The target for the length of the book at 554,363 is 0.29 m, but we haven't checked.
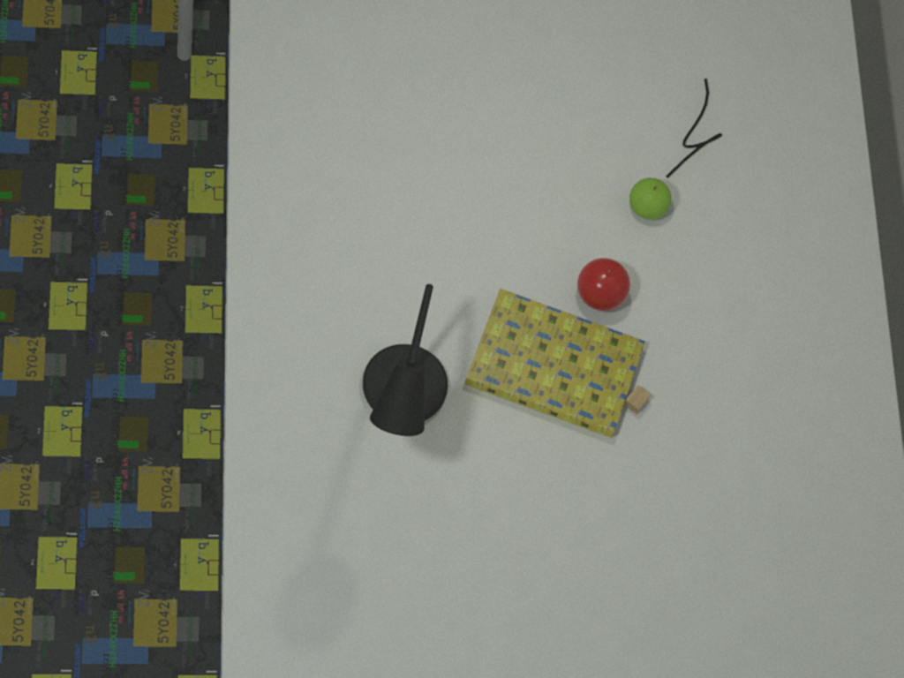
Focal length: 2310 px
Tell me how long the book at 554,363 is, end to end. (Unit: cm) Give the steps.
Distance from the camera ~ 355.1 cm
Edge pixels: (482, 336), (628, 389)
Size in the image = sqrt((628 - 482)**2 + (389 - 336)**2) = 155 px
True size = distance from the camera * size in the image / focal length = 355.1 * 155 / 2310 = 23.8 cm
